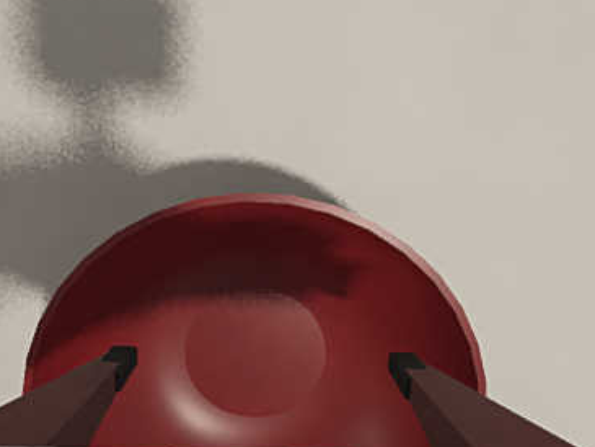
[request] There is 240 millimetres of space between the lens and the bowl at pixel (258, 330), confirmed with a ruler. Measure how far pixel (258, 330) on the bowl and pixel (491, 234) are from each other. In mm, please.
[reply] 144 millimetres
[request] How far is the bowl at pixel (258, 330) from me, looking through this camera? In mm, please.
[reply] 240 millimetres
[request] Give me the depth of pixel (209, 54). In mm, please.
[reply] 214 millimetres
